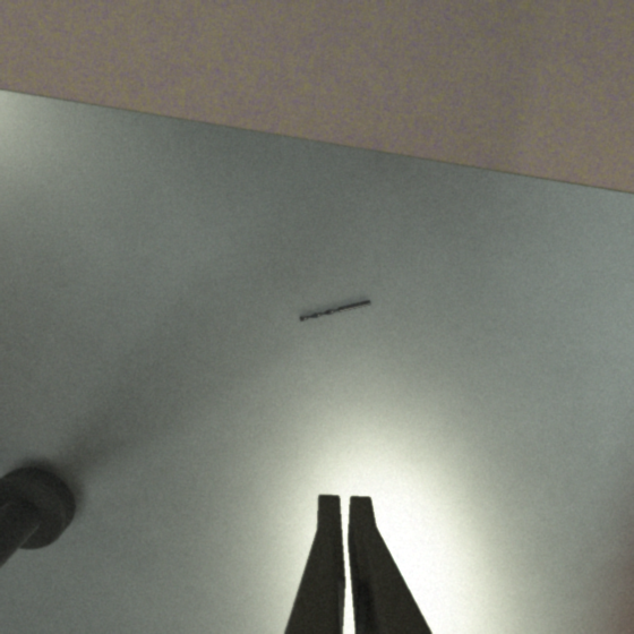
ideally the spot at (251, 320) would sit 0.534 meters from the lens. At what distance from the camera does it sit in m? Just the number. 0.399
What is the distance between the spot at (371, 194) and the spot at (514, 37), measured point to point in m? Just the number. 1.075
